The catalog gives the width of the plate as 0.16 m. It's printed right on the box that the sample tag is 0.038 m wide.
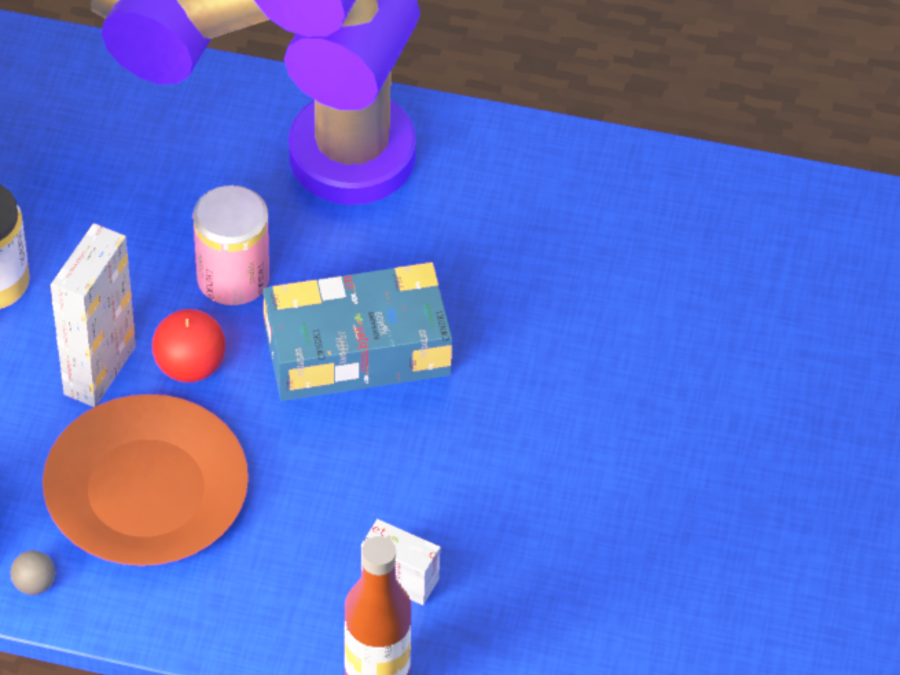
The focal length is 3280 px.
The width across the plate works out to 0.16 m.
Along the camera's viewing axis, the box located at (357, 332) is 2.59 m out.
